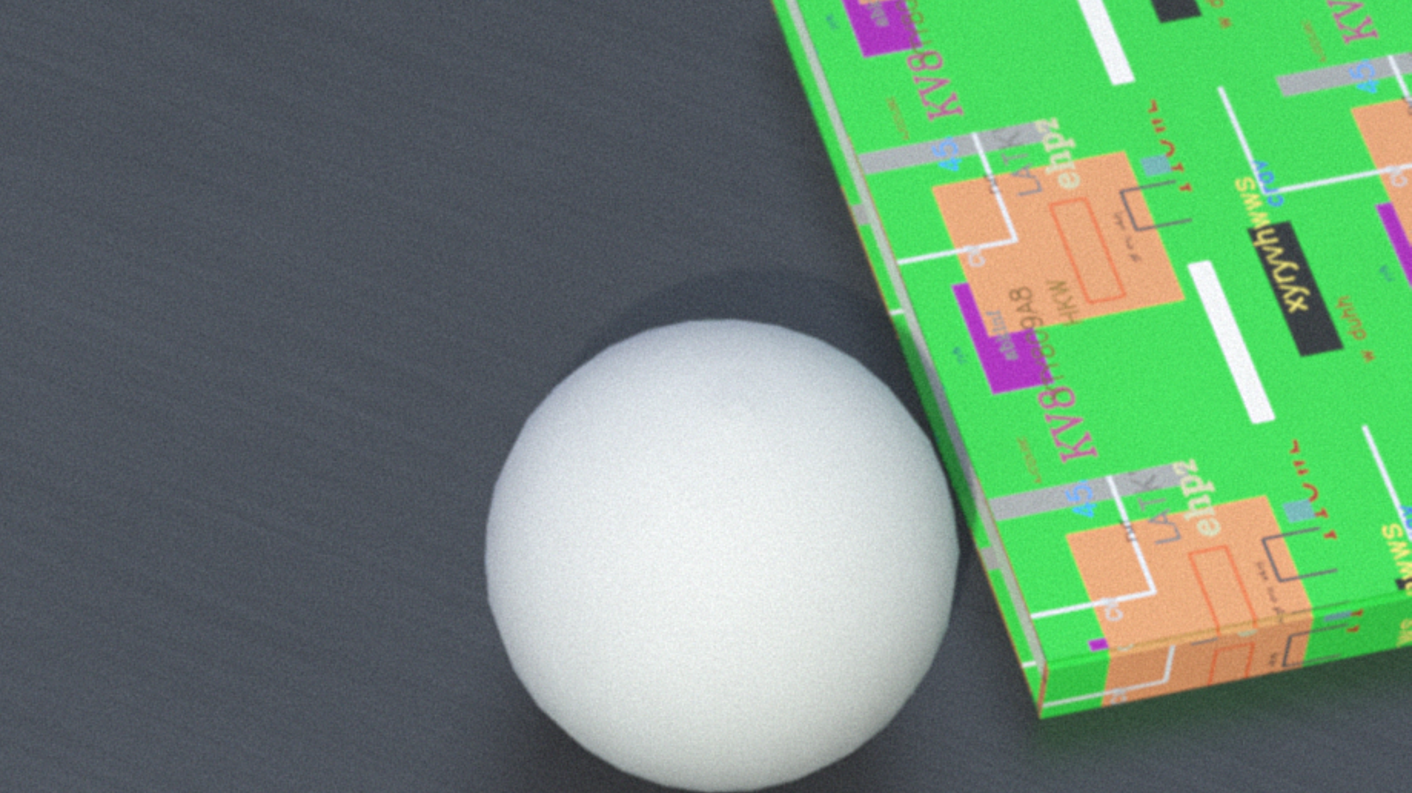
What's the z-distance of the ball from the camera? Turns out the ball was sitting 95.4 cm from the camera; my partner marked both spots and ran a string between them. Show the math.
Depth ≈ 95.4 cm (your figure)
No estimate is needed, so the answer is 95.4 cm.
